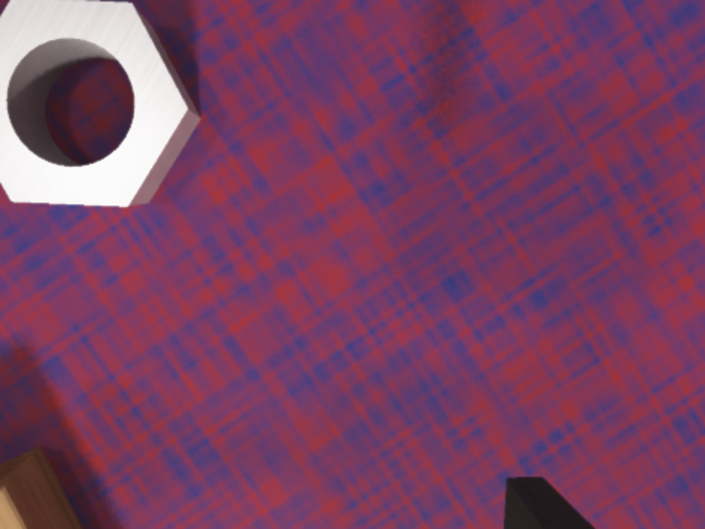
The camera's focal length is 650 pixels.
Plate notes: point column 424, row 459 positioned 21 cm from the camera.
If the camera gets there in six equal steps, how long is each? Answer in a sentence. That would be 3.5 cm.
